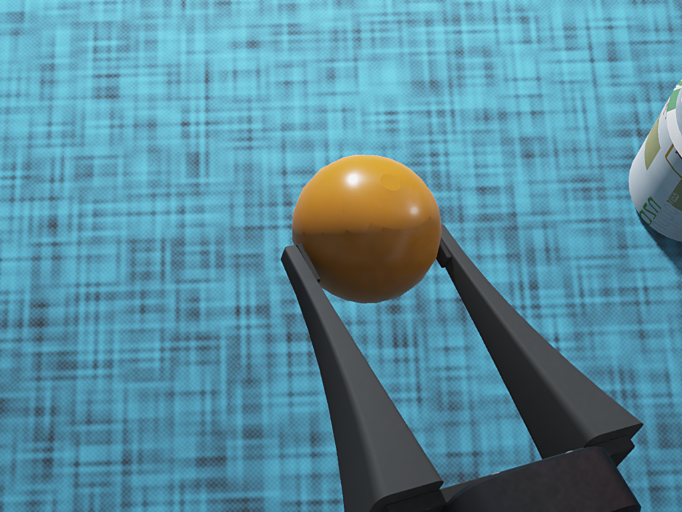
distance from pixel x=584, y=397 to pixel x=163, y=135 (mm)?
326
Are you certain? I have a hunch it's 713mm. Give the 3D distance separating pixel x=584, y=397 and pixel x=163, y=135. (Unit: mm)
326
